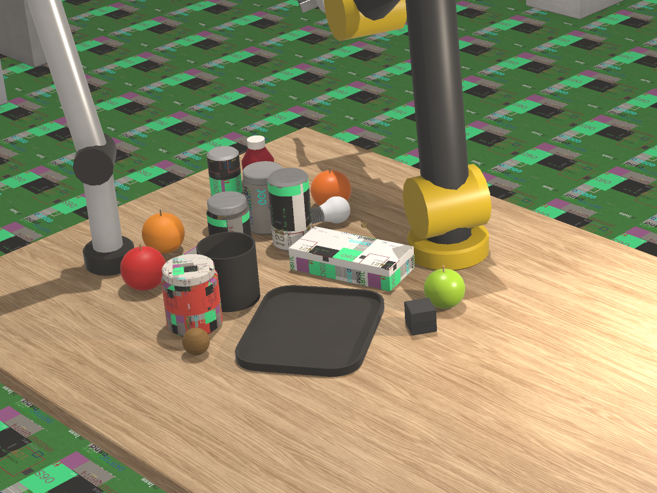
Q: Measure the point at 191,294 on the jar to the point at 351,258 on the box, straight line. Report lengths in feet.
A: From the point at 191,294 on the jar to the point at 351,258 on the box it is 0.9 feet.
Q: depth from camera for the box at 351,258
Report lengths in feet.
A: Relative to the camera, the box at 351,258 sits at a depth of 7.9 feet.
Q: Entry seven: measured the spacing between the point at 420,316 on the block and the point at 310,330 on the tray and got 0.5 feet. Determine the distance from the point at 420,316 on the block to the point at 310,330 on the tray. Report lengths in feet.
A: The segment joining the point at 420,316 on the block and the point at 310,330 on the tray has a length of 0.5 feet.
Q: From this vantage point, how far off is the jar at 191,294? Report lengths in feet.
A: The camera is separated from the jar at 191,294 by 6.9 feet.
